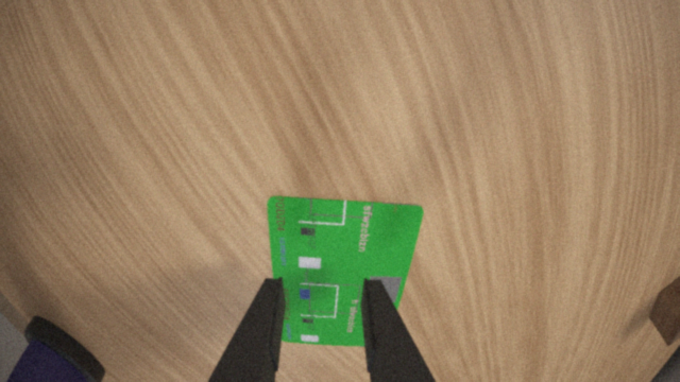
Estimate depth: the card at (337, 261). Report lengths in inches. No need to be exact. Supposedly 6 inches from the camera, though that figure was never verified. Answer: about 5 inches
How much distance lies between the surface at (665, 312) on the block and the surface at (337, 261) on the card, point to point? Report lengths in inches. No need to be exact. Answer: about 10 inches
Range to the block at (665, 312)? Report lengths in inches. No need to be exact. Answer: about 5 inches
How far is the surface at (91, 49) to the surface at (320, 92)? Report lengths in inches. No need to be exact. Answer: about 3 inches
